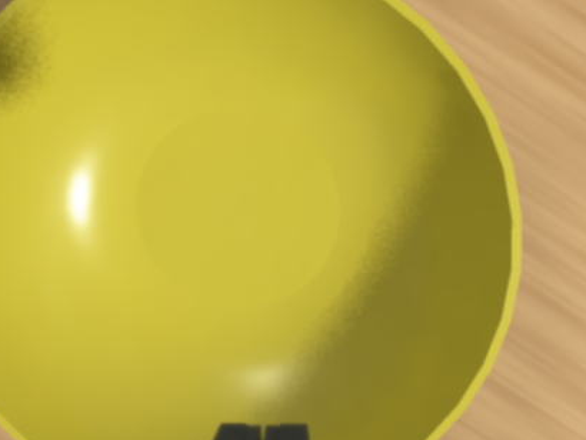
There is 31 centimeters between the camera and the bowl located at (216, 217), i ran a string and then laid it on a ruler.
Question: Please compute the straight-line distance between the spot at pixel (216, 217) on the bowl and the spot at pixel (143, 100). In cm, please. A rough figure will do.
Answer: 6

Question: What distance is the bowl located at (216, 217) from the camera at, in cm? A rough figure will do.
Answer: 31

